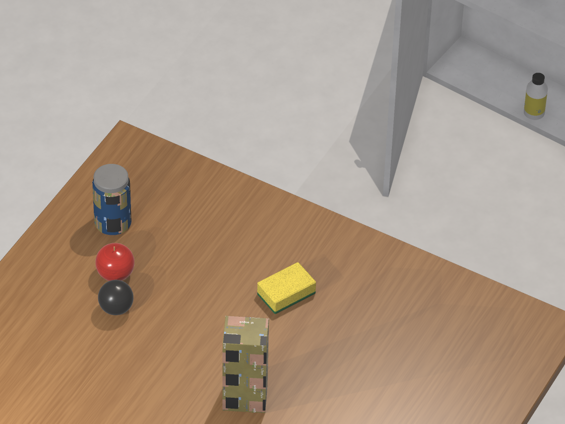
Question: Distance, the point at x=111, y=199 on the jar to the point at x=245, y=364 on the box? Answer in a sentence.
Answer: The straight-line distance between the point at x=111, y=199 on the jar and the point at x=245, y=364 on the box is 50 cm.

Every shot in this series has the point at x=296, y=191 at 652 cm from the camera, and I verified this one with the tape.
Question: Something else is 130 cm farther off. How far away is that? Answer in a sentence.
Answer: Going by the figure you gave, it's 782 cm.

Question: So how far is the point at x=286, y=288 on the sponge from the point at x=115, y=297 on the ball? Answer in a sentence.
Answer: The vector from the point at x=286, y=288 on the sponge to the point at x=115, y=297 on the ball has a length of 32 cm.

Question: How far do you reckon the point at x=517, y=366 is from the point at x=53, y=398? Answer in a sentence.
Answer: A string stretched from the point at x=517, y=366 to the point at x=53, y=398 would measure 86 cm.

